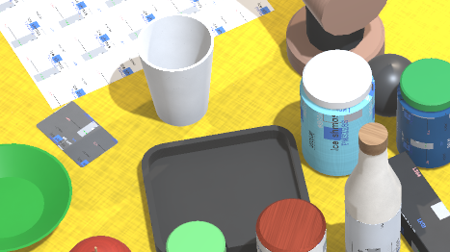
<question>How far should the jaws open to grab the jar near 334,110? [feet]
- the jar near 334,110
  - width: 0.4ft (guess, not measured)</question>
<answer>0.3ft</answer>
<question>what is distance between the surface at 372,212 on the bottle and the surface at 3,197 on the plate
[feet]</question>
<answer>1.5ft</answer>
